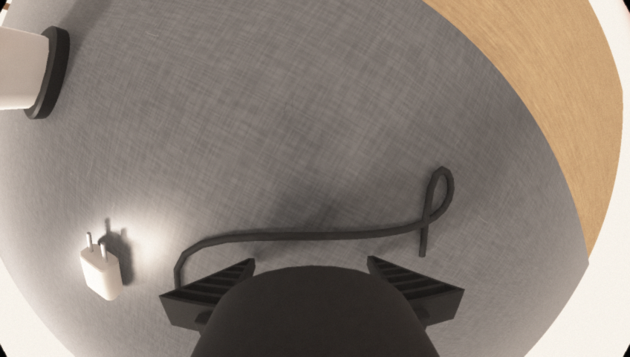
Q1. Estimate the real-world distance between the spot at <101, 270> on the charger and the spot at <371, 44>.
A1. 23.2cm

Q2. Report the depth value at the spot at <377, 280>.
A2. 5.4cm

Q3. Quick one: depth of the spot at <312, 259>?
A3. 12.4cm

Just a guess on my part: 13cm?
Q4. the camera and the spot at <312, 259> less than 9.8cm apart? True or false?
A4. false

